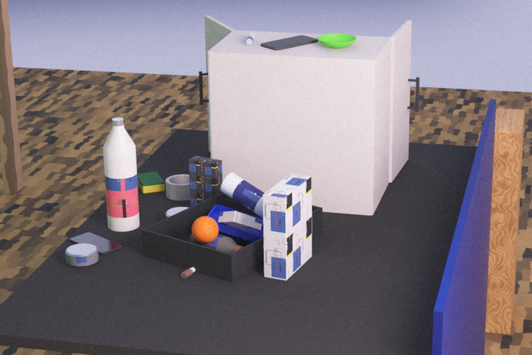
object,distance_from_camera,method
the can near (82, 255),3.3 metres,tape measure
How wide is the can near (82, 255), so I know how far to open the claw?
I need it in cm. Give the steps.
Distance from the camera = 330.0 cm (given)
Endpoints: (65, 255), (98, 255)
Size in the image = 98 - 65 = 33 px
Focal length: about 1270 px
True size = distance from the camera * size in the image / focal length = 330.0 * 33 / 1270 = 8.6 cm
